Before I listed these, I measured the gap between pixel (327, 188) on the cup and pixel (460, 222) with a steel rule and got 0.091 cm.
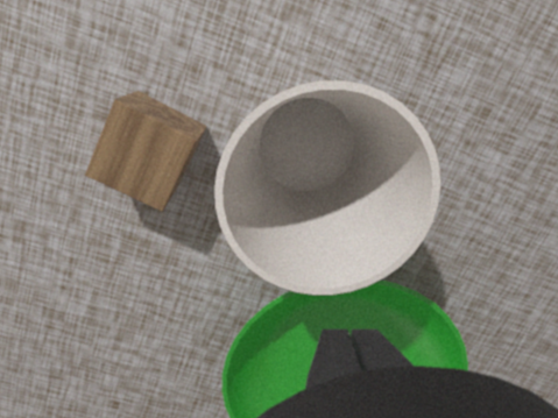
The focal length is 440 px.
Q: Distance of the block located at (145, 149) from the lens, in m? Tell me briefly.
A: It's roughly 0.214 m from the lens.
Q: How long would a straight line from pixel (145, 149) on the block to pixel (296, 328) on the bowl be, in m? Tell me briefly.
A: Estimated: 0.161 m.
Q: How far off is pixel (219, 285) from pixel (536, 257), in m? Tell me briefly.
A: The distance is about 0.211 m.
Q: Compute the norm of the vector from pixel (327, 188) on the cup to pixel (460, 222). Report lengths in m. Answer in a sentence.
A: About 0.091 m, going by the photo. Is 0.091 cm a typo?
